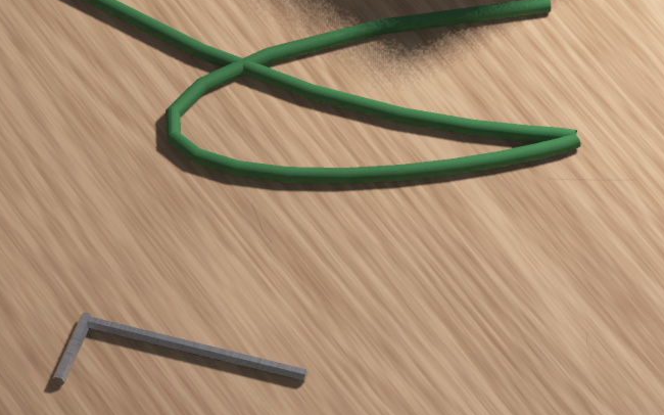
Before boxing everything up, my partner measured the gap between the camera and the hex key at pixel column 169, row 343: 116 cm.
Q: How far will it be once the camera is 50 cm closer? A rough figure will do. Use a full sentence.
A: Going by the figure you gave, it's 66 cm.
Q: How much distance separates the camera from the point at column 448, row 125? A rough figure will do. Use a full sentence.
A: The distance from the camera to the point at column 448, row 125 is 121 cm.
